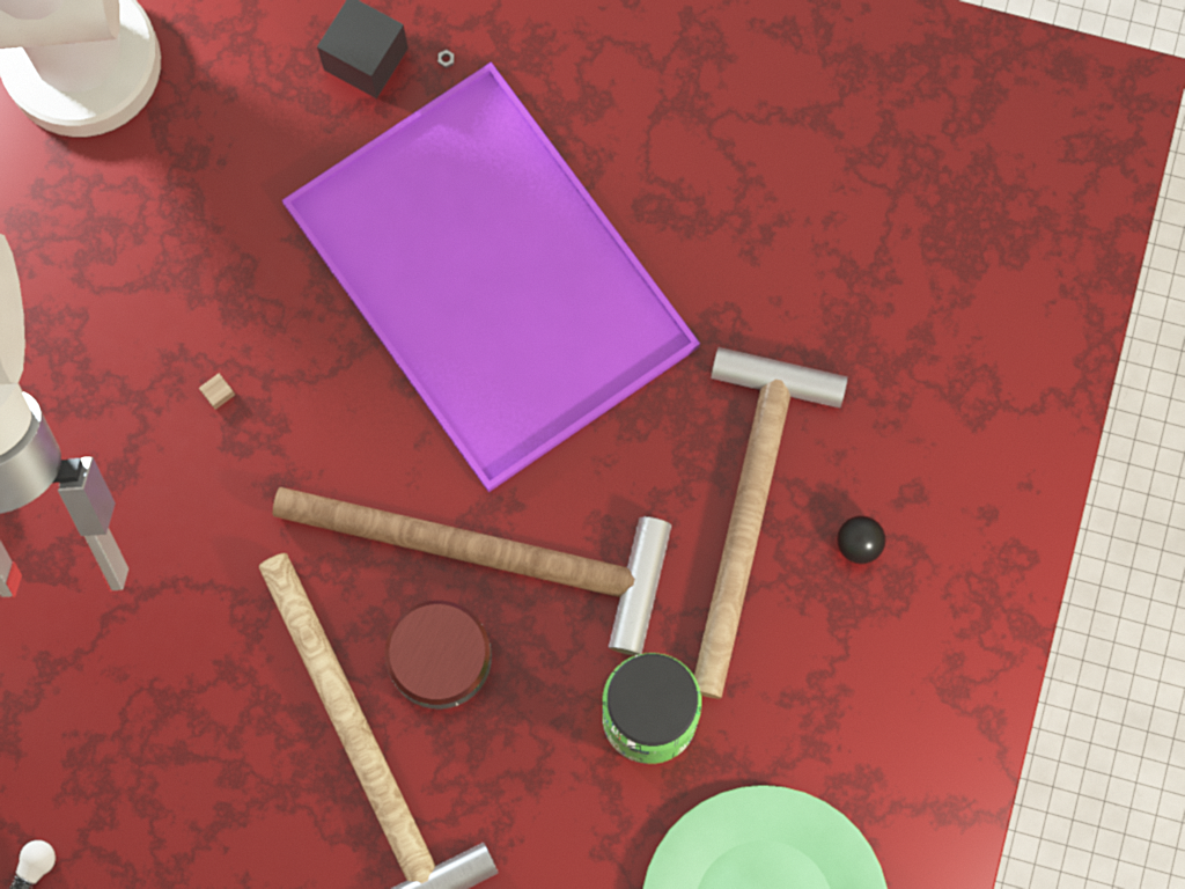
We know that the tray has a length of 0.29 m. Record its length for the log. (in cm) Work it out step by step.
True size ≈ 29.0 cm (given)
Answer: 29.0 cm
